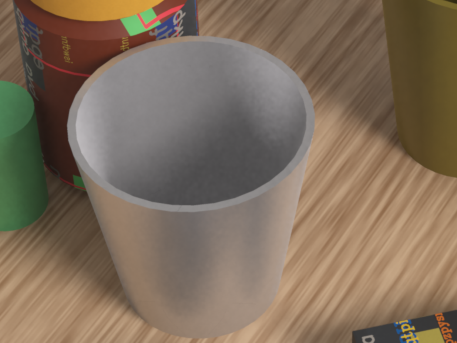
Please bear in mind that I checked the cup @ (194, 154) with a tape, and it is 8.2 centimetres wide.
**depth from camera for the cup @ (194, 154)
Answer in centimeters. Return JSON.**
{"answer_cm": 67.9}

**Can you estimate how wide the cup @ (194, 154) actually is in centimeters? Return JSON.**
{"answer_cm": 8.2}

